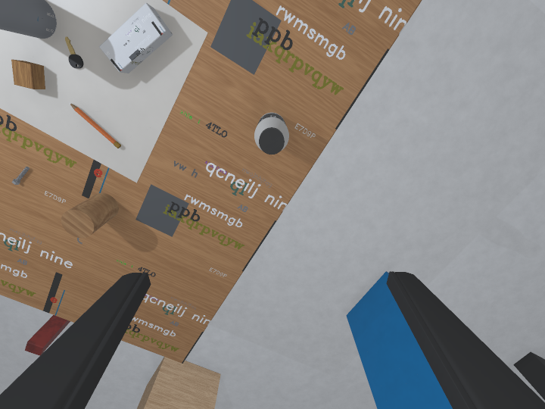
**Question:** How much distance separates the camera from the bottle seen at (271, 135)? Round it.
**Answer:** ~31 centimetres

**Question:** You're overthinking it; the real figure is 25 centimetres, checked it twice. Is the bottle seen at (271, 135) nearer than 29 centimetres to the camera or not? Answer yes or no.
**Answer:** Yes

